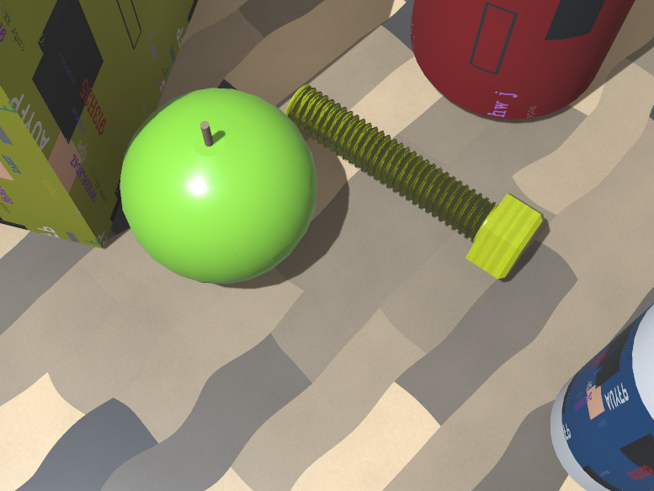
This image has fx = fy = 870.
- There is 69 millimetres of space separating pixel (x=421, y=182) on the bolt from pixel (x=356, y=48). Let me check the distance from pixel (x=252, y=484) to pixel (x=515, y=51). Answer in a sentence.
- I get 154 millimetres.
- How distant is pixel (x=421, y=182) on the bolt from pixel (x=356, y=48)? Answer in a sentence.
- I get 69 millimetres.
